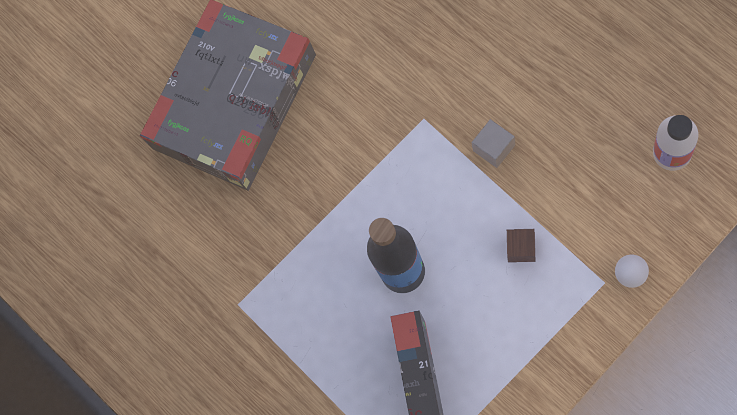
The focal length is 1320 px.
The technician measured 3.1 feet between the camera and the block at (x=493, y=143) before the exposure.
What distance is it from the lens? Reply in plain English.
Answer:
Measured from the camera, the block at (x=493, y=143) is 3.1 feet away.
